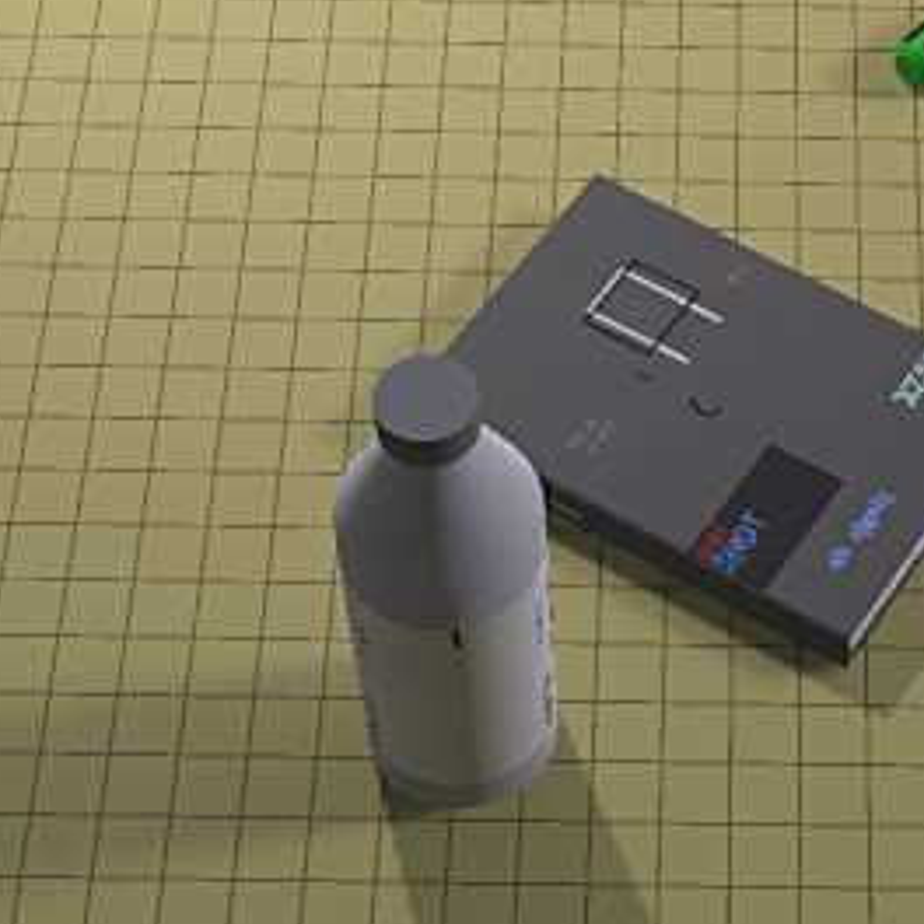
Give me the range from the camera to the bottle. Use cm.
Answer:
89
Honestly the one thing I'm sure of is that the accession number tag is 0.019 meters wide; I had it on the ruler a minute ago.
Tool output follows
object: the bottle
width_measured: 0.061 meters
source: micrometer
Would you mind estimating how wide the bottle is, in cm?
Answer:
6.1
